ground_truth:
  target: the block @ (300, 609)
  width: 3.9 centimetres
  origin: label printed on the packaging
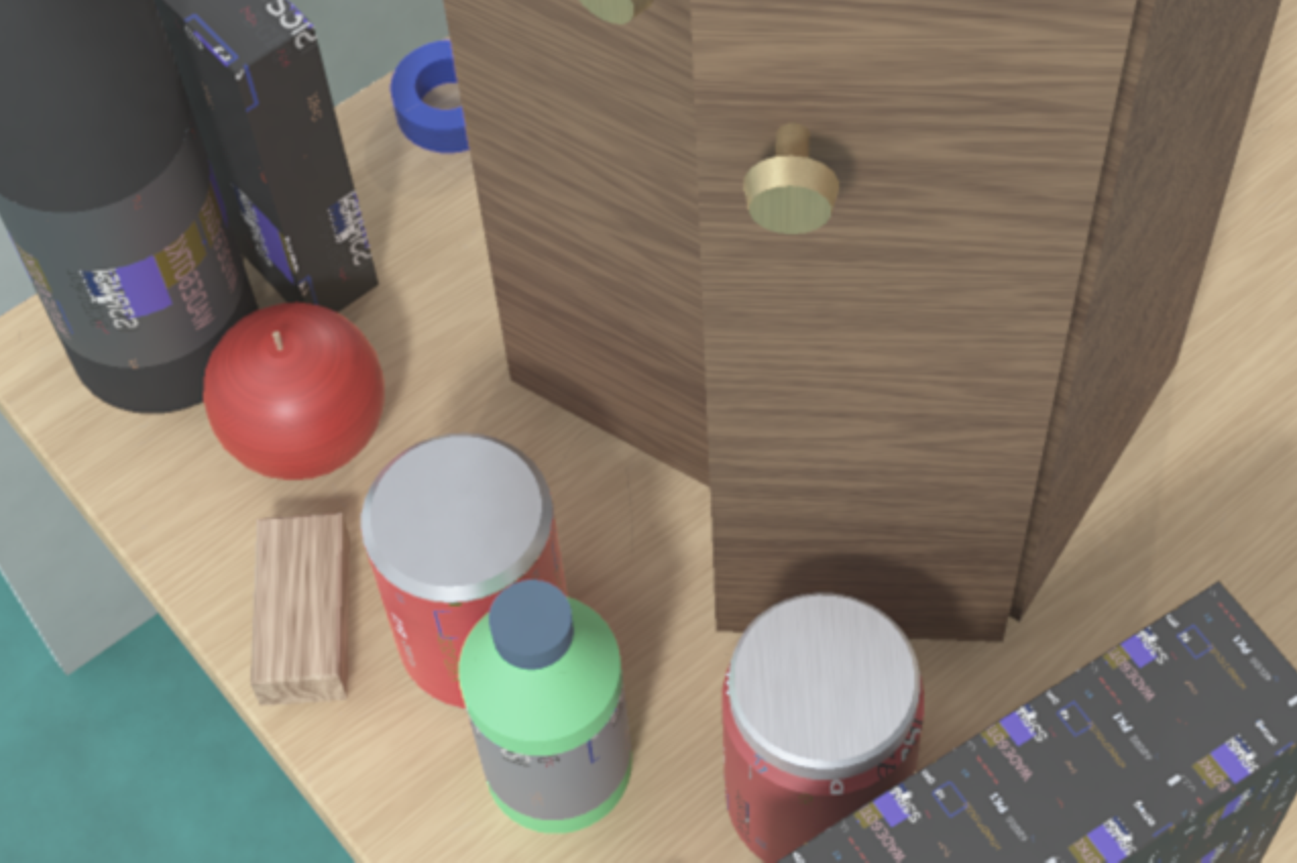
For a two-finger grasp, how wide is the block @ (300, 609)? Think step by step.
True size ≈ 3.9 cm, as given
So the width is 3.9 cm.
